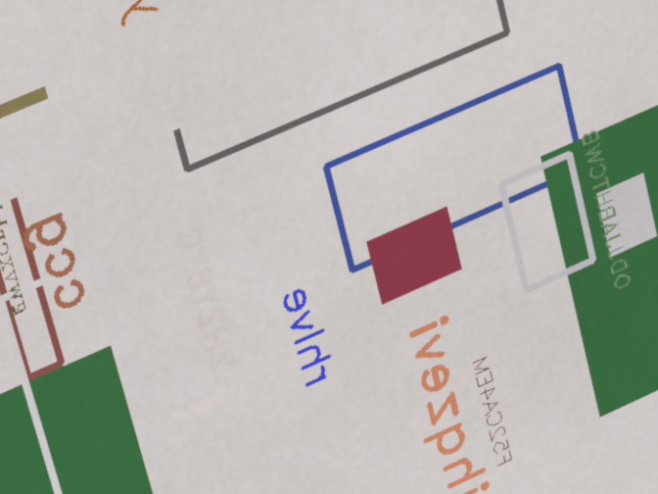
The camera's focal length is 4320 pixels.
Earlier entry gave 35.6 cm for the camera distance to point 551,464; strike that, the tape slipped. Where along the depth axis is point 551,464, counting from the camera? 45.8 cm.
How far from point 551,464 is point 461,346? 1.9 cm.
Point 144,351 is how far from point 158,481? 1.4 cm.
